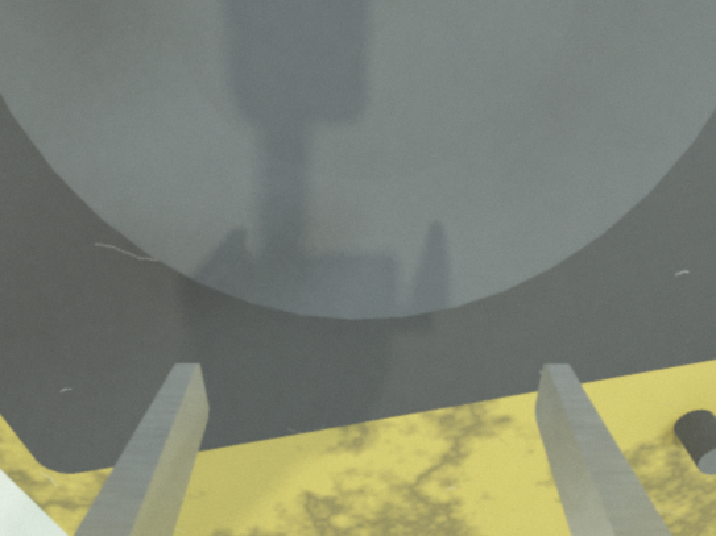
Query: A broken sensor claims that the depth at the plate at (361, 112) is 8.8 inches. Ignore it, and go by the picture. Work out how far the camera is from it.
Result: Approx. 8 inches.
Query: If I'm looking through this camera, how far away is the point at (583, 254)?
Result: Approx. 9.5 inches.
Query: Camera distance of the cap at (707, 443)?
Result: Approx. 11 inches.
